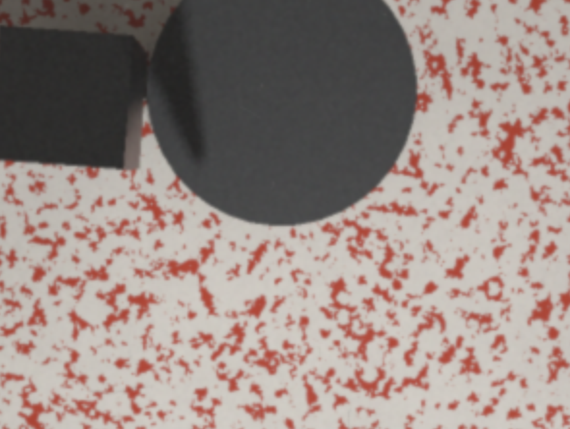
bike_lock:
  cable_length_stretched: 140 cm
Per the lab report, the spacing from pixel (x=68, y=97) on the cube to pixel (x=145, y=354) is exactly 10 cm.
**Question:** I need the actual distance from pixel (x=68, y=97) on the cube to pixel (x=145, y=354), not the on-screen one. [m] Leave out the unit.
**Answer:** 0.1

